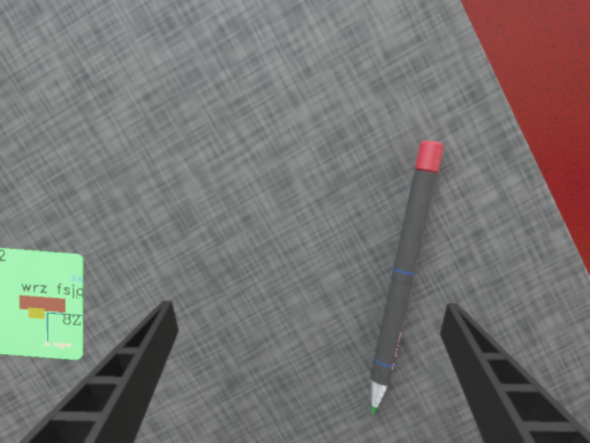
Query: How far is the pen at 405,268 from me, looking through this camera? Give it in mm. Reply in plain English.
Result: I'd say 160mm.
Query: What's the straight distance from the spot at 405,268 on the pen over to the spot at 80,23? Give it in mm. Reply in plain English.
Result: Straight line: 185mm.
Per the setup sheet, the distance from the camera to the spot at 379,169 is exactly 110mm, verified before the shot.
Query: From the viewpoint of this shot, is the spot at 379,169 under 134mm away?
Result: Yep.
